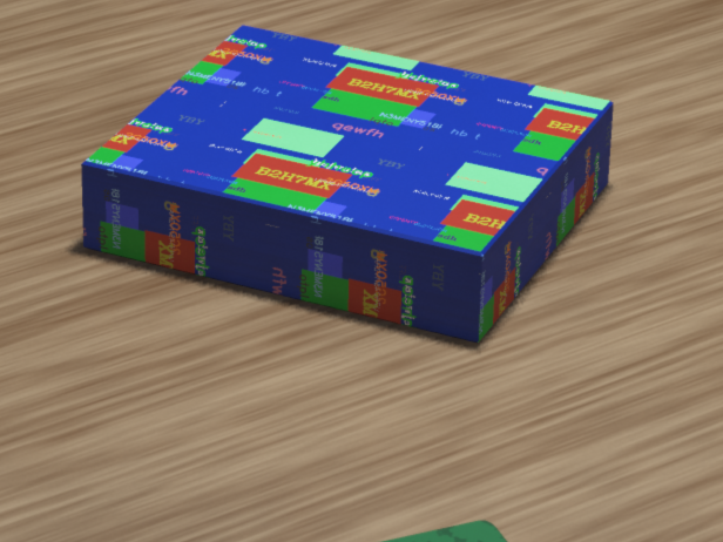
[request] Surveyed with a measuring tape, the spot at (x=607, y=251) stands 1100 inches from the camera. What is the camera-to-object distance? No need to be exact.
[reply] 1100 inches can't be right. It looks like about 31 inches.
